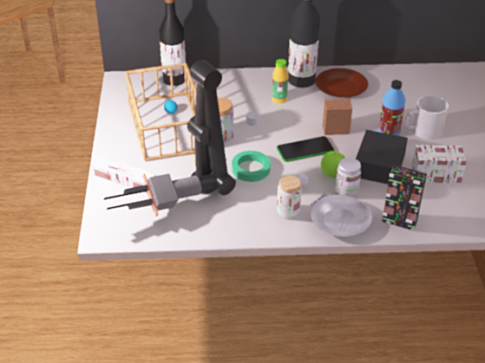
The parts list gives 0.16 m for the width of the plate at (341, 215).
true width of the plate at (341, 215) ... 0.16 m.
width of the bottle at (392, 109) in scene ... 0.06 m.
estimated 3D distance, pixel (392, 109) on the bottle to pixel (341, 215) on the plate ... 0.39 m.
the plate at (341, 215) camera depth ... 2.17 m.
